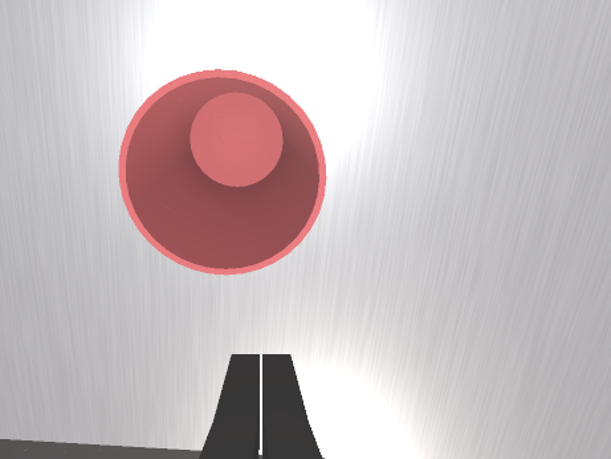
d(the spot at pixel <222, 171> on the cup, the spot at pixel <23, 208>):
5.2 inches
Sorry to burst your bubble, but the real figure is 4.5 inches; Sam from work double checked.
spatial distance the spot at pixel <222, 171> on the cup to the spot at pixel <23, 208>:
4.5 inches
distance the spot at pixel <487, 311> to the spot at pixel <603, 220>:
3.1 inches
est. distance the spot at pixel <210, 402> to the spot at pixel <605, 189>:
10.3 inches
